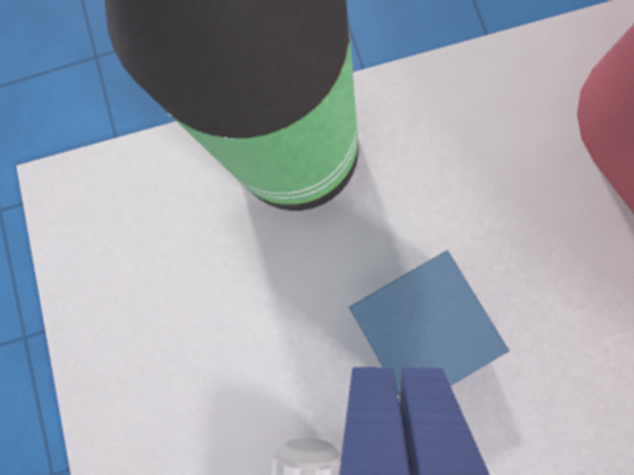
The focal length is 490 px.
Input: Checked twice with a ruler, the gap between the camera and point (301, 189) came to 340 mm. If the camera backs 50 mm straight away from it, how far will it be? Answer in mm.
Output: 390 mm
